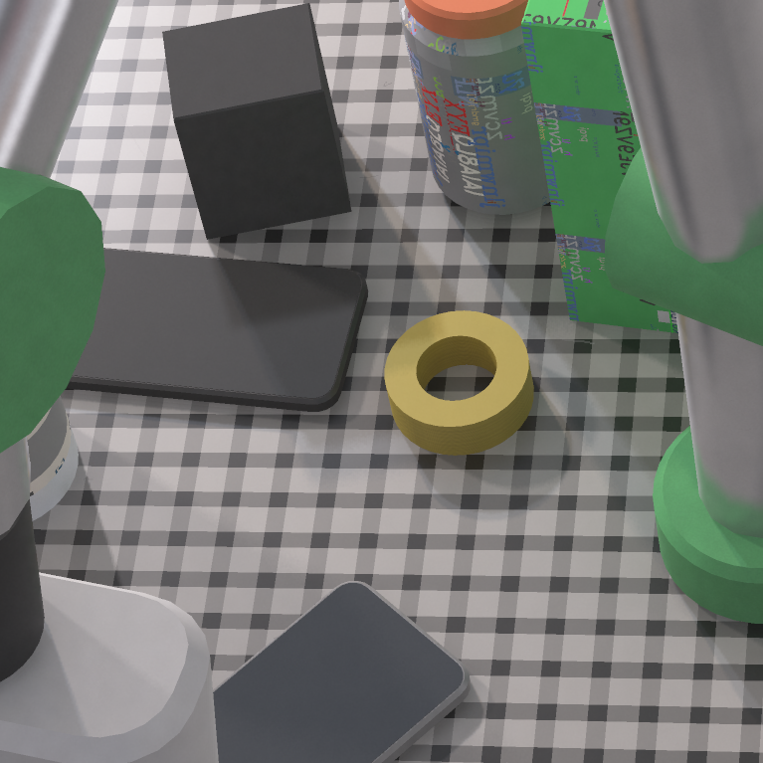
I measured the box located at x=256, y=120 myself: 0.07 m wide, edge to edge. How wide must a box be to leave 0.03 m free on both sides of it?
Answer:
0.13 m
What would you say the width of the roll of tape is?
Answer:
0.06 m
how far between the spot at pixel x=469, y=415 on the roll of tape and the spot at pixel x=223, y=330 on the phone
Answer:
0.13 m
